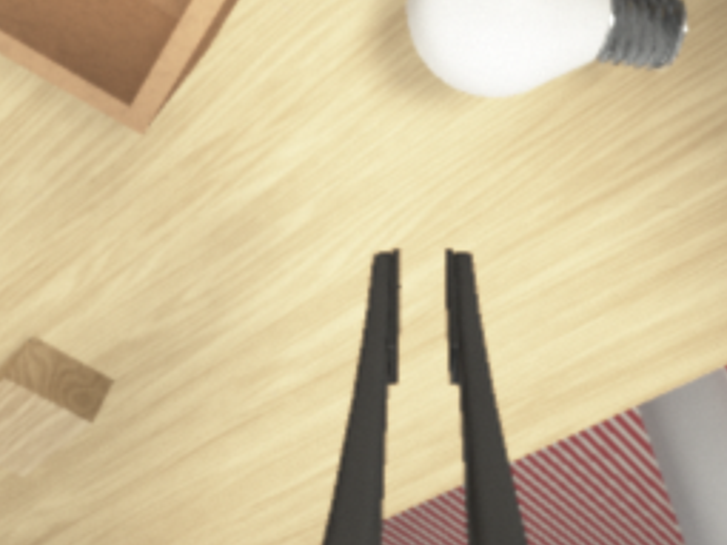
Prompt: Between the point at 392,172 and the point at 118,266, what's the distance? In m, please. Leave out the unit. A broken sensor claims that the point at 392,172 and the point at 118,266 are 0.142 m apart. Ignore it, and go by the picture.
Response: 0.144

